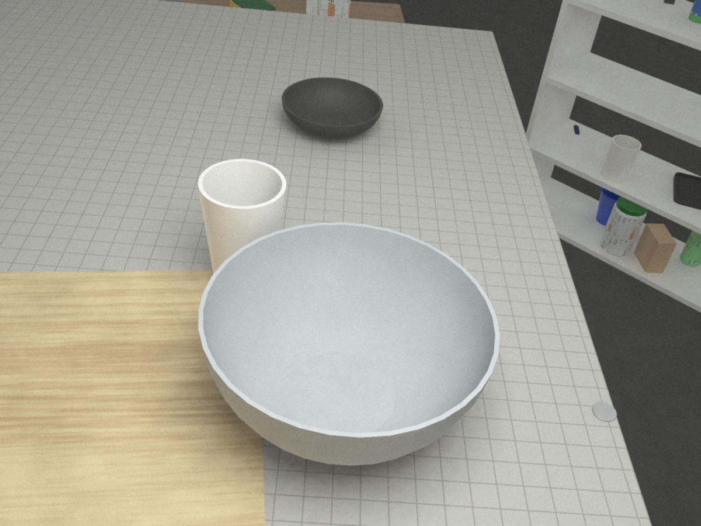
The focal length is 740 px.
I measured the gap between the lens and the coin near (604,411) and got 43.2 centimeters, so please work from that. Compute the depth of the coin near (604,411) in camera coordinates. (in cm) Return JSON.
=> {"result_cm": 43.2}
